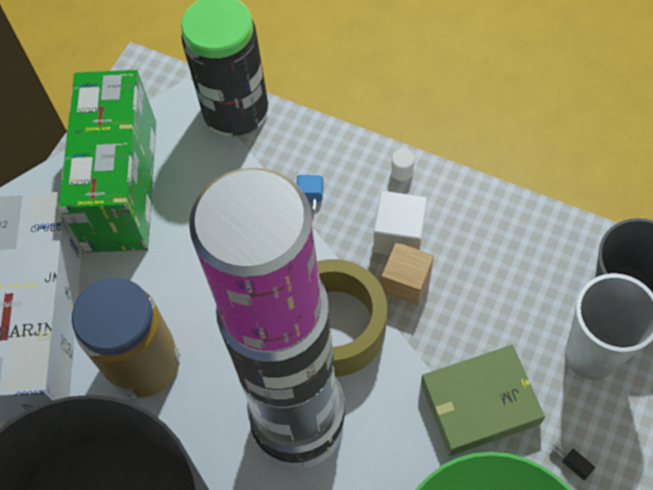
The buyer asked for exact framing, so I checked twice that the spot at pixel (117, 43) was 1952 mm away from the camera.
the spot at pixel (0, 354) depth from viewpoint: 828 mm
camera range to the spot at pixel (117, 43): 1952 mm
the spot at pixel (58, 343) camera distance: 855 mm
